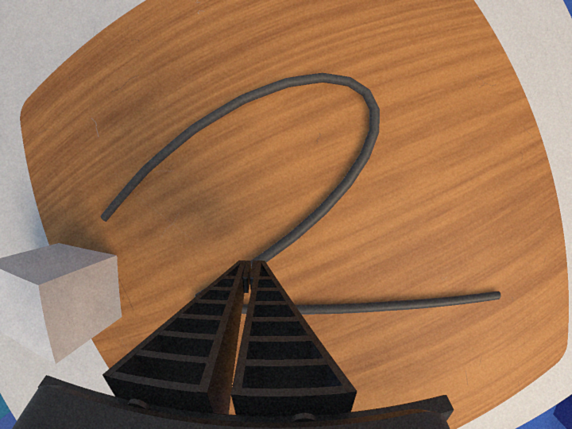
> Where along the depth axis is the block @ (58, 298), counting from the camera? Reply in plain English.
The block @ (58, 298) sits 0.111 meters from the camera.
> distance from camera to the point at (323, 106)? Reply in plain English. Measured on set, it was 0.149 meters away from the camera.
The depth of the point at (323, 106) is 0.149 meters.
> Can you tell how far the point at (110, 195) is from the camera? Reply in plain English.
In camera coordinates, the point at (110, 195) has a depth of 0.163 meters.
